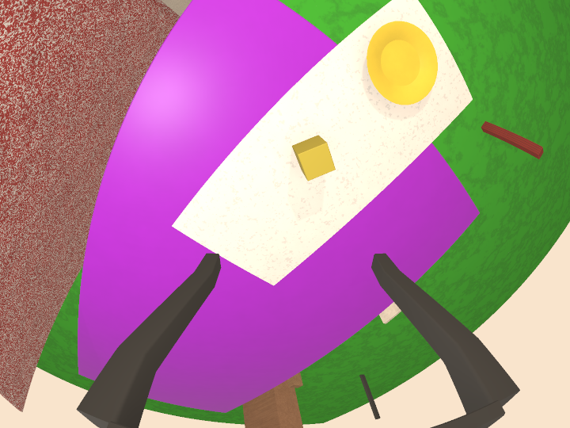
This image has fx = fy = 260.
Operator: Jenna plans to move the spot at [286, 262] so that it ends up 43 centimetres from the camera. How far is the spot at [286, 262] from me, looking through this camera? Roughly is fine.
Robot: 54 centimetres.
